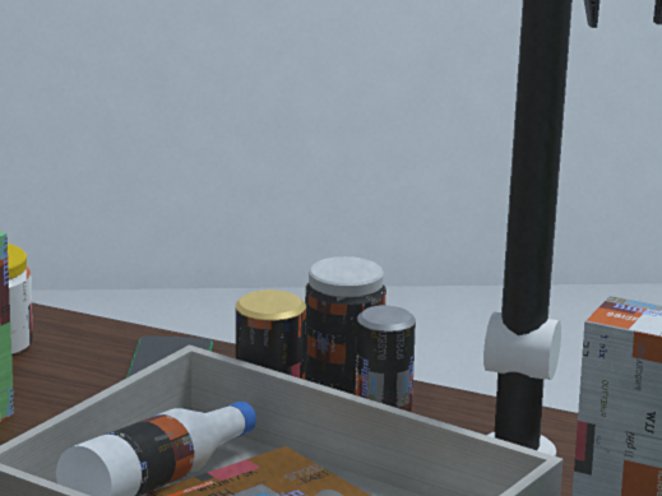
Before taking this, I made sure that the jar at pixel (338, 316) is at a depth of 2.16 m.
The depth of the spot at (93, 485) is 1.88 m.
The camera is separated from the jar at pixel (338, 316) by 2.16 m.
